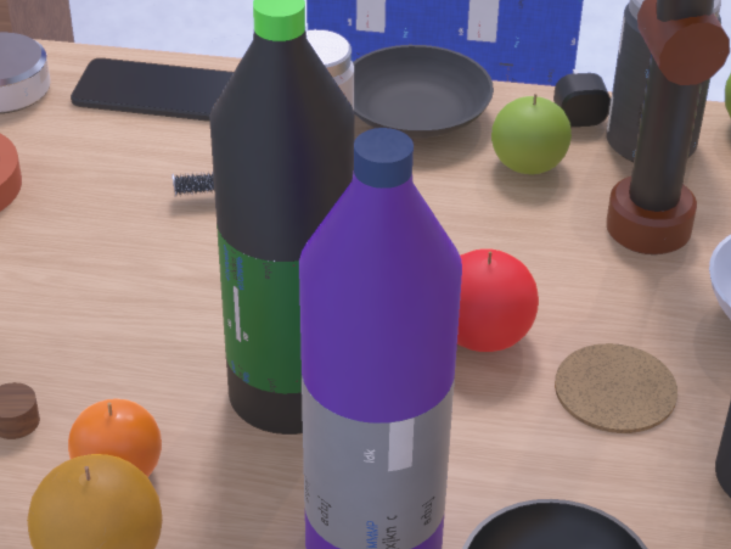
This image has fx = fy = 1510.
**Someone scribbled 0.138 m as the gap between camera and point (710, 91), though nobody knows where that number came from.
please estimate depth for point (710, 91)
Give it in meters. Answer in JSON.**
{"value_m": 2.774}

